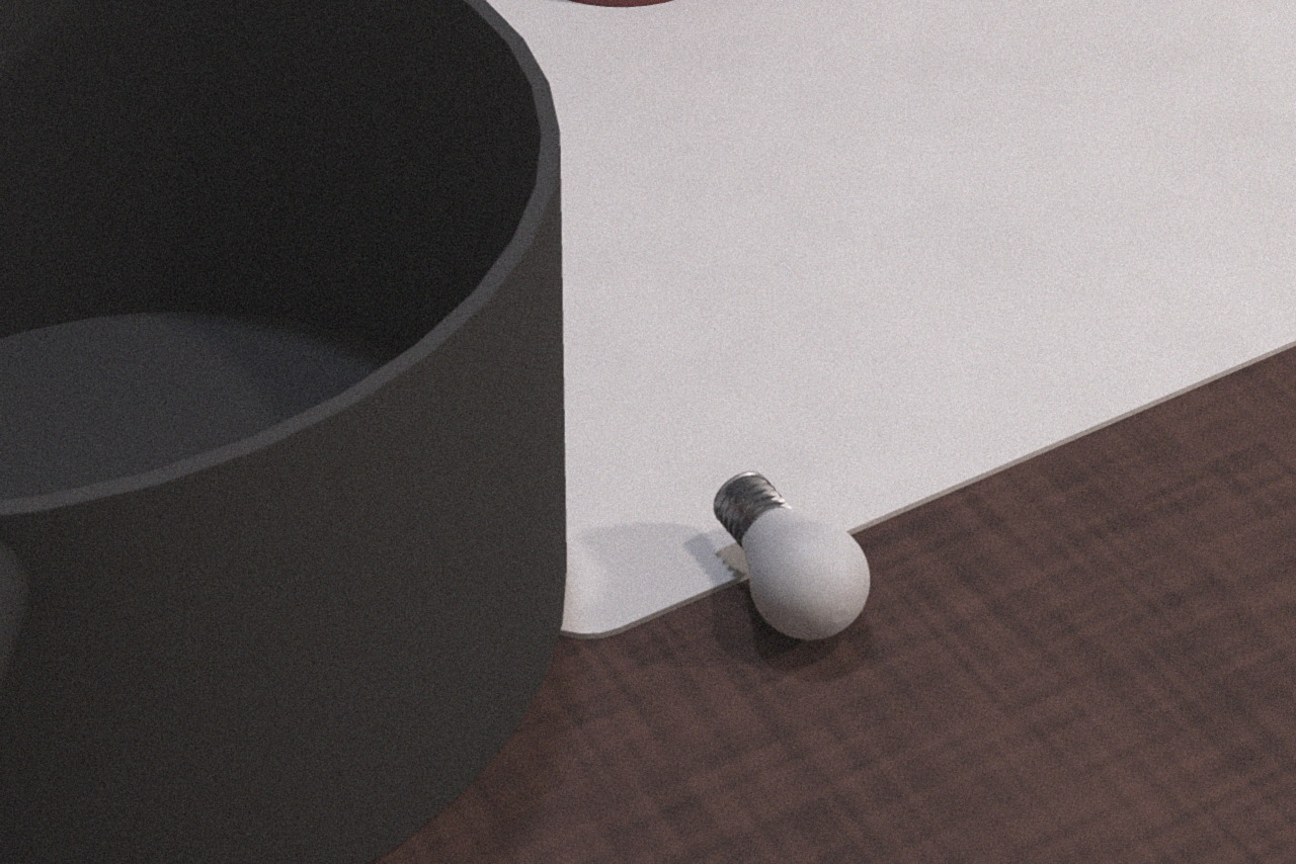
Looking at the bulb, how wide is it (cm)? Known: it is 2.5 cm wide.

2.5

